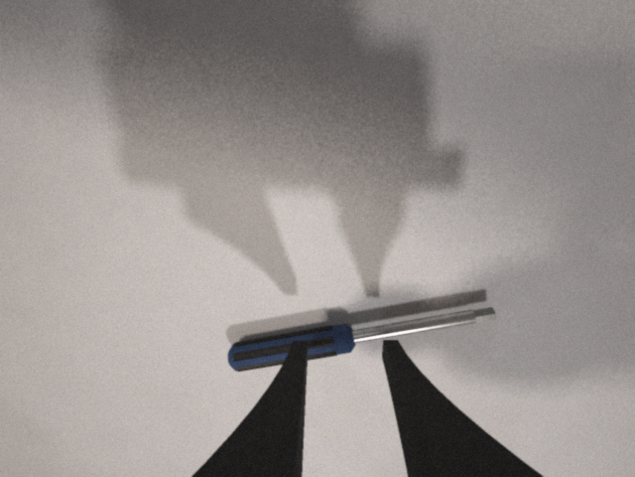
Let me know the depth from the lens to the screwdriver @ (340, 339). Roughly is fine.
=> 0.16 m
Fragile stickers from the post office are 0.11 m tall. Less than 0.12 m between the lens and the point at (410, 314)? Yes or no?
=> no
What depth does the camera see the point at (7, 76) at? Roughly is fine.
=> 0.13 m
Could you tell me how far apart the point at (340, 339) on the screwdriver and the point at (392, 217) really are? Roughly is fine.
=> 0.07 m
